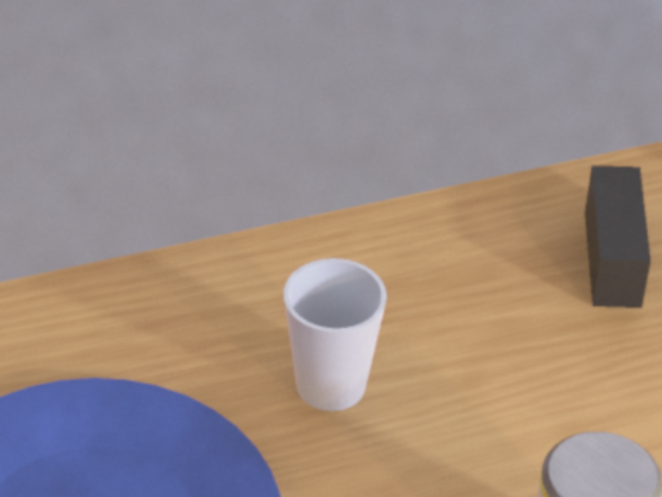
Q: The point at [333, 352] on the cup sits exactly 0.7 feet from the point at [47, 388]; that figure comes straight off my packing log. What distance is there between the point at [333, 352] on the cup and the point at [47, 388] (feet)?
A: 0.7 feet
